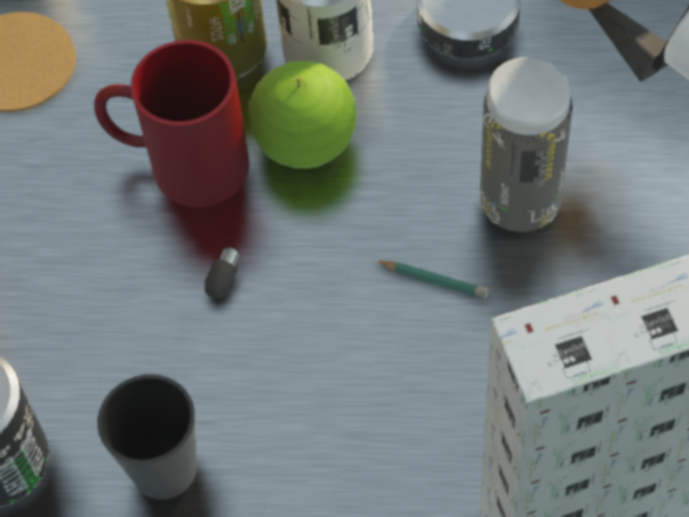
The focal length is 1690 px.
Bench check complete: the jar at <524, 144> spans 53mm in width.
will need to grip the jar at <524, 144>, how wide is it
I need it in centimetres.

5.3

